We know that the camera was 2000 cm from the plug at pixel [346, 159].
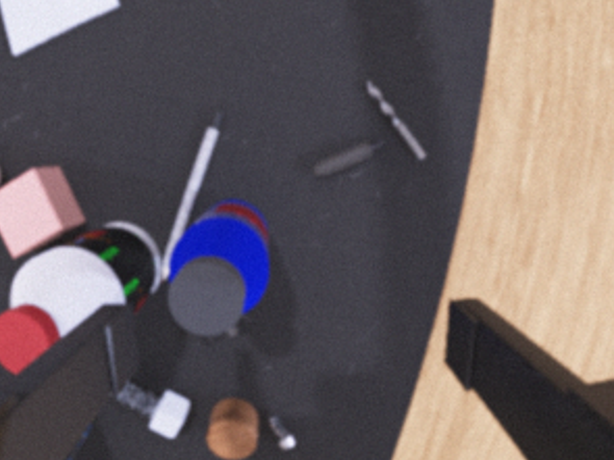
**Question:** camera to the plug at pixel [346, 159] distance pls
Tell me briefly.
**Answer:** Roughly 32.8 cm. The 2000 cm figure must have the wrong number or unit.

